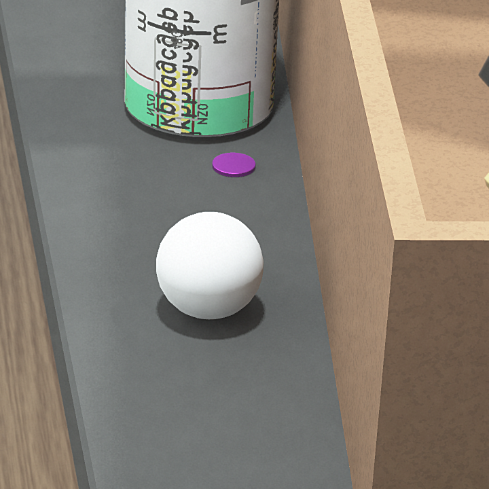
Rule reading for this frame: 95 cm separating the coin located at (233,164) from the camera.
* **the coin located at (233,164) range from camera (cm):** 95
